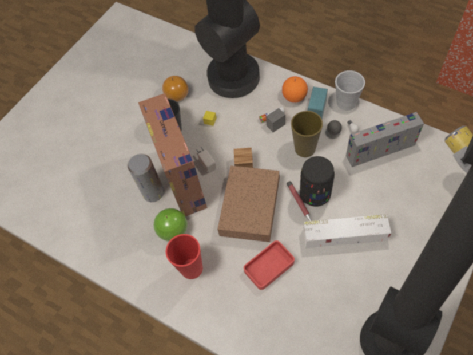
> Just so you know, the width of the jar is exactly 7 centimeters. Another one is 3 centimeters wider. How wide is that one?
10 centimeters
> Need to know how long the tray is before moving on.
10.4 centimeters
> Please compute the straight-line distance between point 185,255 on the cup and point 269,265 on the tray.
18.4 centimeters
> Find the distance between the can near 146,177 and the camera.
105.8 centimeters
